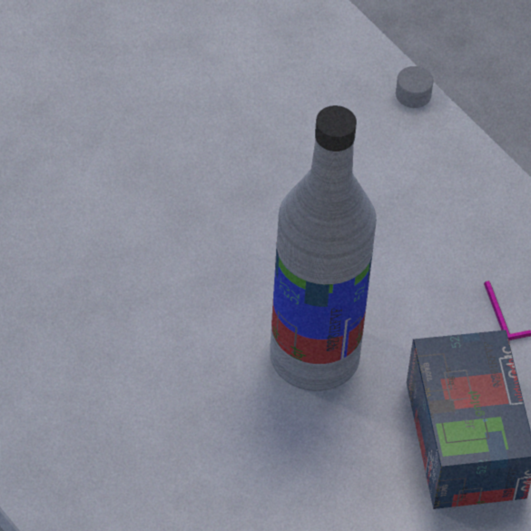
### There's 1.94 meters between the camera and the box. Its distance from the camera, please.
1.94 meters

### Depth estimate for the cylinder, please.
2.19 meters

